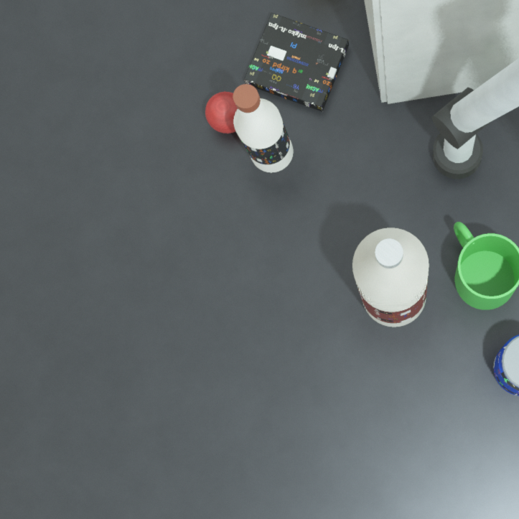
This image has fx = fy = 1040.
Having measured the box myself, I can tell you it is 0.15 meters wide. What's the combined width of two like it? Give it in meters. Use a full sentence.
Going by the figure you gave, it's 0.3 meters.

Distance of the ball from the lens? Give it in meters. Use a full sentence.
The camera is separated from the ball by 1.8 meters.

